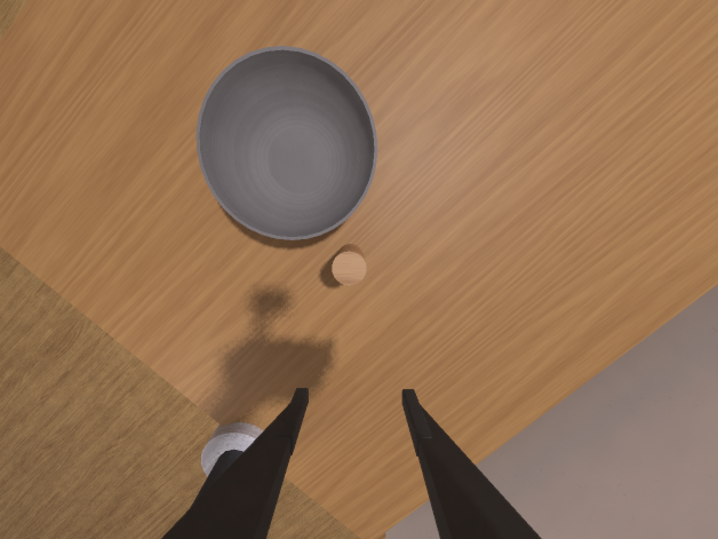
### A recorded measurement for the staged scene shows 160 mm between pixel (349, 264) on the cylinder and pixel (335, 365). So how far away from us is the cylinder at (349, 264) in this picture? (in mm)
226

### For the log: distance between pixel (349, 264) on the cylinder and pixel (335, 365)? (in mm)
160

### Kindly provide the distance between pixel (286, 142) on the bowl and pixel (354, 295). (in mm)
183

